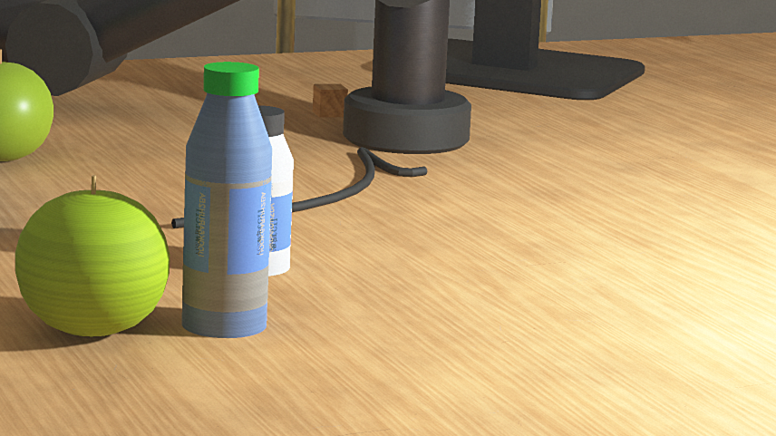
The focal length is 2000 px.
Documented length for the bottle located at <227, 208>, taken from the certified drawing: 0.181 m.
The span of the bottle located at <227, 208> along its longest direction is 0.181 m.
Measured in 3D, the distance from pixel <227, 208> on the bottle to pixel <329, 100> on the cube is 0.686 m.
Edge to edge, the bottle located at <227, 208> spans 0.056 m.
